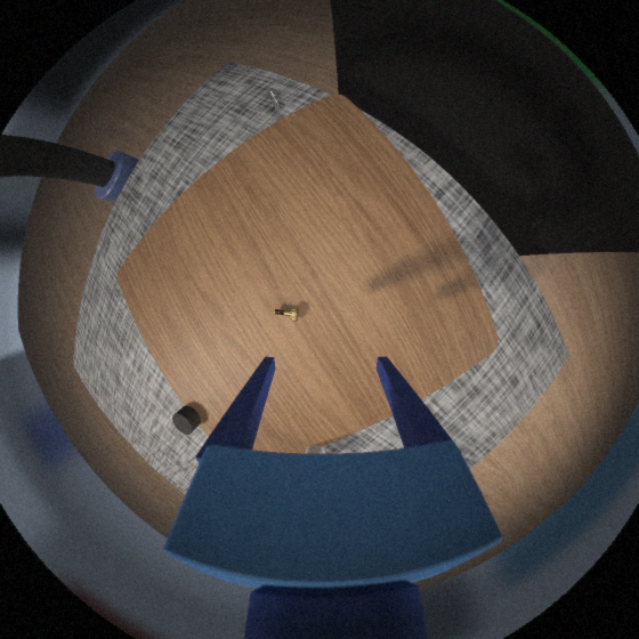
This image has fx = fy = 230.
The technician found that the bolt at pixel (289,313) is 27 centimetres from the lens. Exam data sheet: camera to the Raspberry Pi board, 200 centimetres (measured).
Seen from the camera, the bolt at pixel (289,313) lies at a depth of 27 centimetres.
